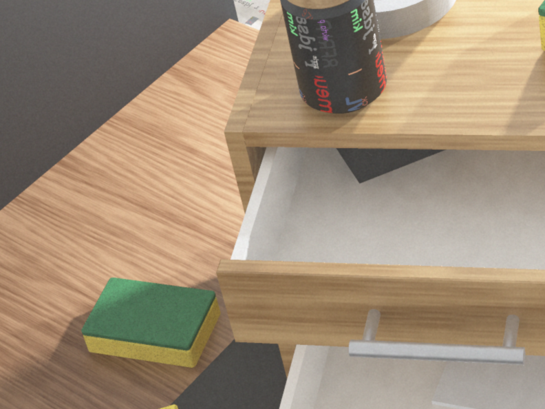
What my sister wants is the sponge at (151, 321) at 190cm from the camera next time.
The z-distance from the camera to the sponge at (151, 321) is 147.8cm.
